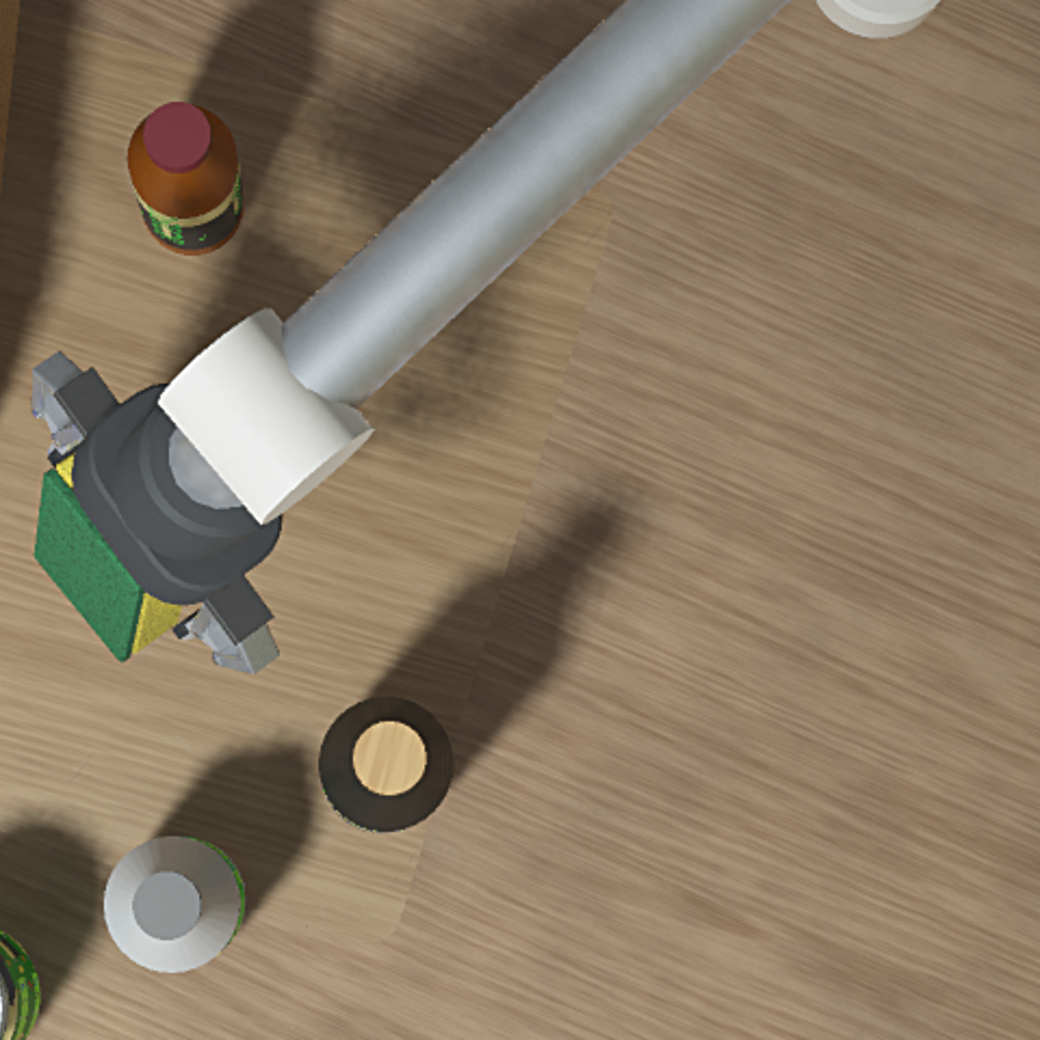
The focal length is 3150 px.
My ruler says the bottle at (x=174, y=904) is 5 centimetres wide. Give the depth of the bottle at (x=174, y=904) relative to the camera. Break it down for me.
True size ≈ 5.0 cm (given)
Endpoints: (105, 904), (243, 904)
Size in pixels = 243 - 105 = 138 px
Depth = focal length * true size / size in pixels = 3150 * 5.0 / 138 = 114.1 cm
